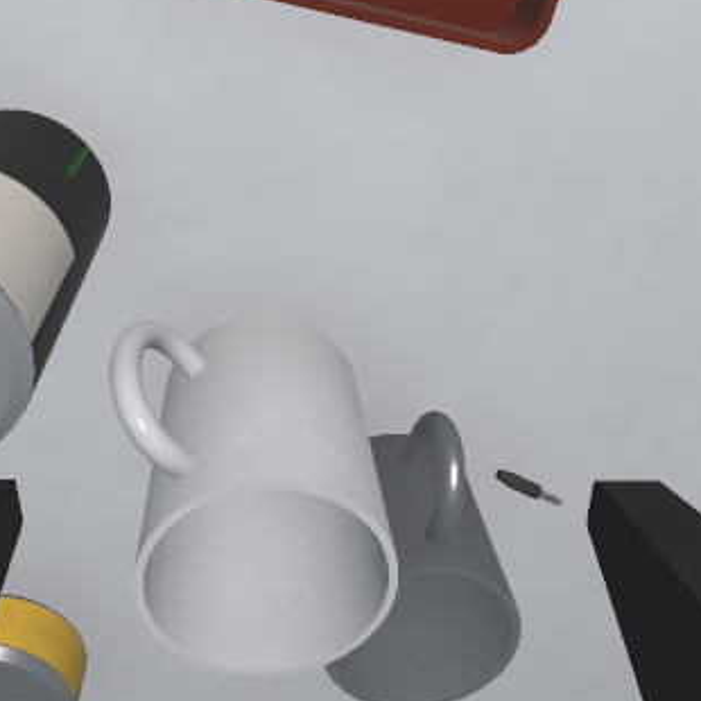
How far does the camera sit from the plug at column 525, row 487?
approximately 37 cm
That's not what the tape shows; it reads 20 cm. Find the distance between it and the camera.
20 cm
